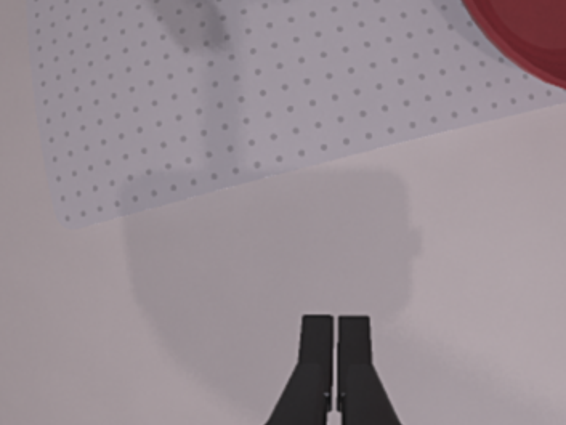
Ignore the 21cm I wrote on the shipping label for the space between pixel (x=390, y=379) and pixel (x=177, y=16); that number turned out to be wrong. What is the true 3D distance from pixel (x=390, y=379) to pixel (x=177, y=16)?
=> 18.8cm
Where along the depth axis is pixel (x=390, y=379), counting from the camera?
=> 18.9cm
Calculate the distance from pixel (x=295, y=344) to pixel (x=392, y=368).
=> 4.4cm
